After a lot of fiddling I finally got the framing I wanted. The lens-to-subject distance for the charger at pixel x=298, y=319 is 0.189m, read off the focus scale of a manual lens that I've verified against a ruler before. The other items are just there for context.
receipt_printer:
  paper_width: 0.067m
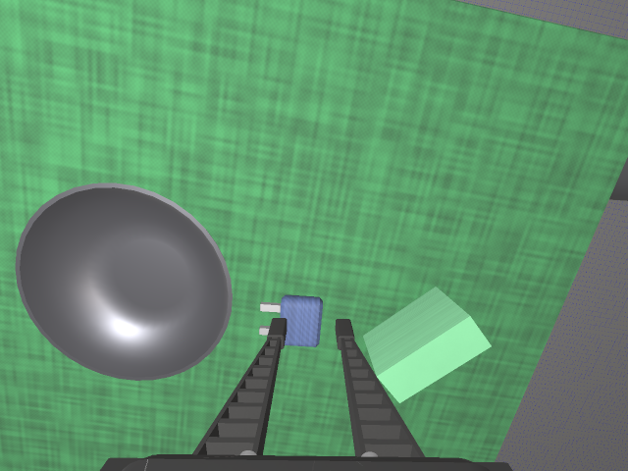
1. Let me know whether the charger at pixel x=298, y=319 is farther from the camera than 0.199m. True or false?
False.
